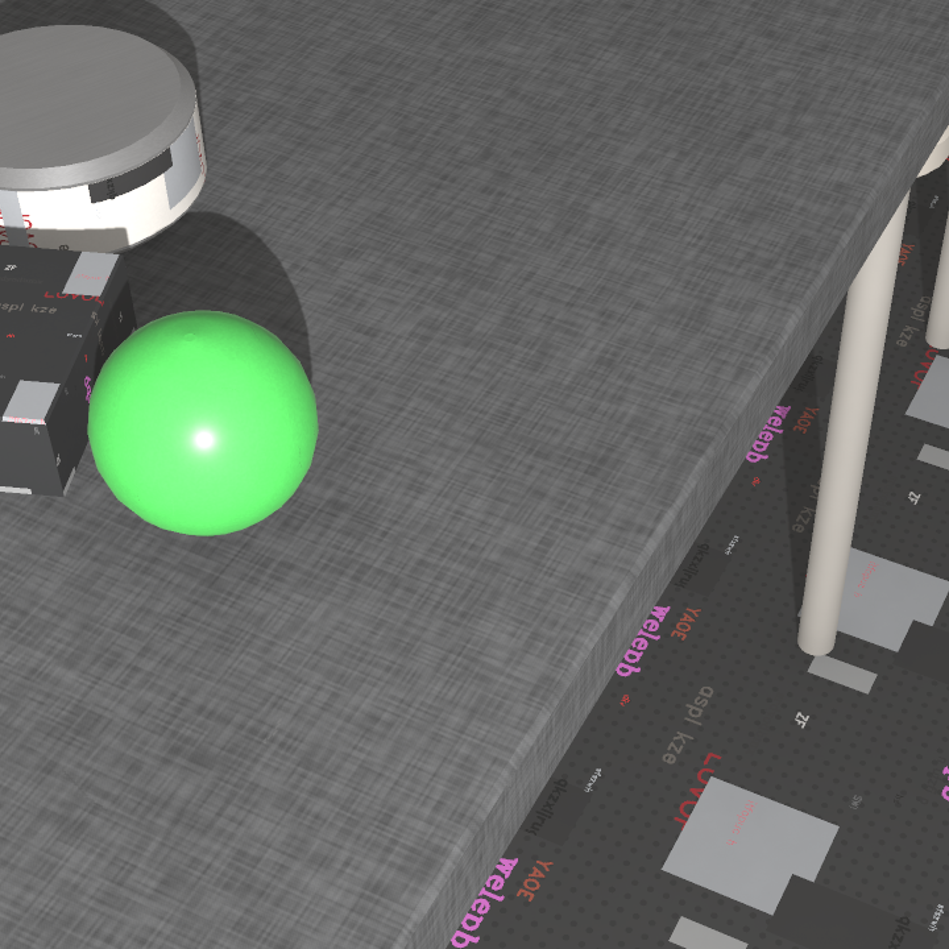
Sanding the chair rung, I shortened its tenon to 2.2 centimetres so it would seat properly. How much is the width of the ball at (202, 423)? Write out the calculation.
Depth ≈ 46.5 cm
Opposite edges: (88, 423), (316, 423)
Size in the image = 316 - 88 = 228 px
Focal length ≈ 1900 px
Real size = depth · size in the image / focal length = 46.5 · 228 / 1900 = 5.6 cm
